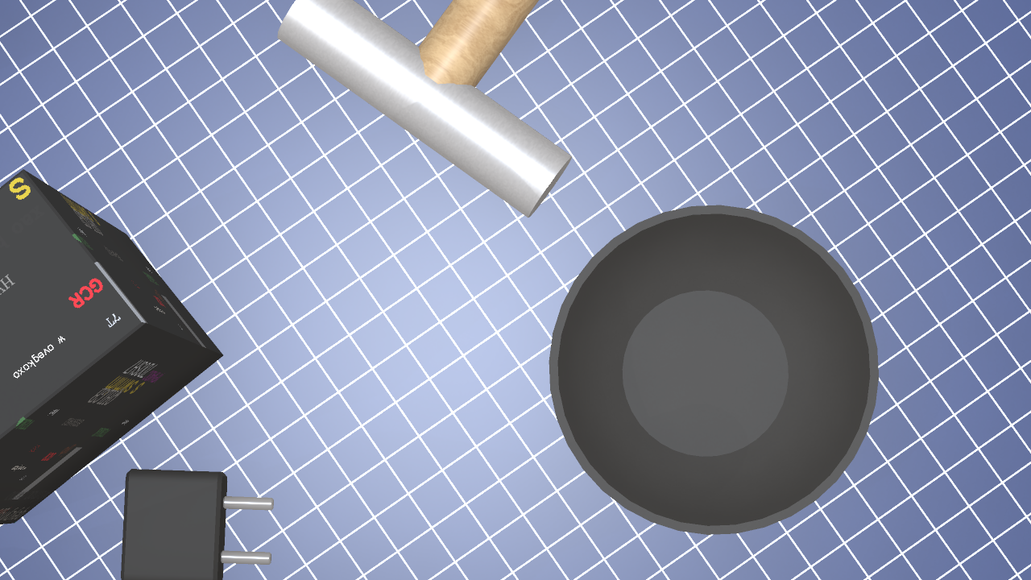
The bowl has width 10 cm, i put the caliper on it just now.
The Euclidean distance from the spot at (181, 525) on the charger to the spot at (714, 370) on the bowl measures 17.4 cm.
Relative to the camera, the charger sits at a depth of 66.2 cm.
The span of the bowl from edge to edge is 10 cm.
